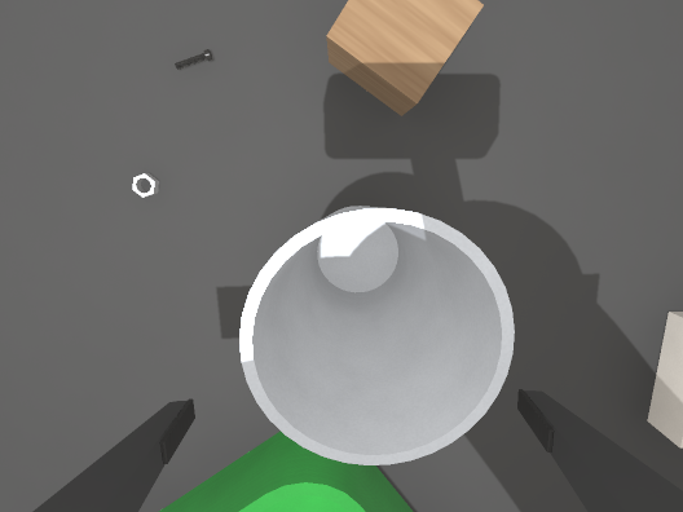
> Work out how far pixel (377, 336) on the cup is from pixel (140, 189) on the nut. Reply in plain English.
130 mm or so.
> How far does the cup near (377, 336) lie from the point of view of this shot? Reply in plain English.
165 mm from the camera.
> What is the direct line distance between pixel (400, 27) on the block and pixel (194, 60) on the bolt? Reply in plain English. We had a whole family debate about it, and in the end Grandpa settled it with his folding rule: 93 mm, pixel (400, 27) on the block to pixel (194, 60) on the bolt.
It's 93 mm, as stated.
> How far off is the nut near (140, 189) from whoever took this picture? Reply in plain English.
203 mm from the camera.
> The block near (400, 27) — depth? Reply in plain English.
154 mm from the camera.
